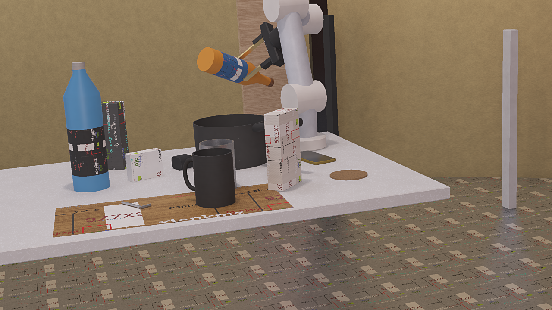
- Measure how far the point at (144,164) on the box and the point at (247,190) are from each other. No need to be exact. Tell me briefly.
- Estimated: 0.3 m.
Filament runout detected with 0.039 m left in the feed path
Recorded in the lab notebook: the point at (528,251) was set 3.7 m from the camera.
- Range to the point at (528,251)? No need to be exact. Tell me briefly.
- 3.7 m, as you mentioned.
